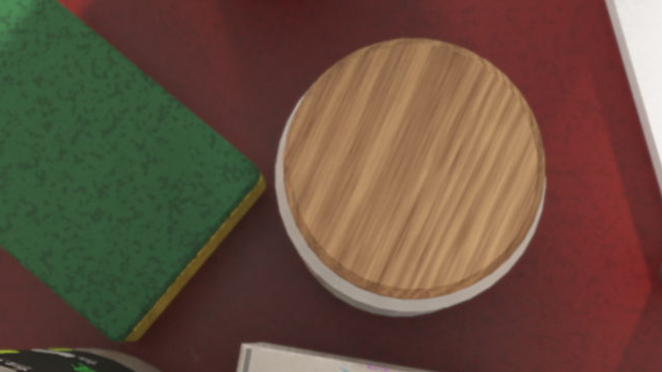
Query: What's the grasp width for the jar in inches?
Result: Around 2.5 in across.
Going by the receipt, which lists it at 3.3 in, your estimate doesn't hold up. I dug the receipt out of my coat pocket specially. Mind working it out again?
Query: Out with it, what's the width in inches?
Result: From what you told me, 3.3 in.
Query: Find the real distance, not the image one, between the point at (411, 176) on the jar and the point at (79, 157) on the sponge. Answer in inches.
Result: Straight line: 5.6 in.
